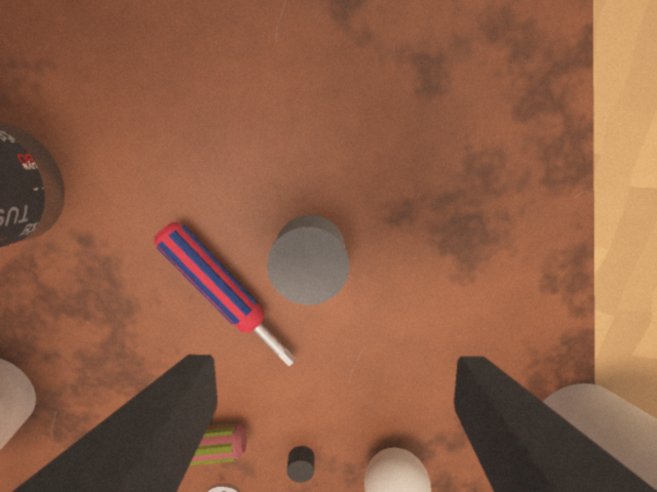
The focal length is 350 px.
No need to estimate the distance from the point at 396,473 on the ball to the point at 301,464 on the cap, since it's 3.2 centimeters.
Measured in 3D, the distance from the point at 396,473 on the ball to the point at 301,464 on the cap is 3.2 centimeters.
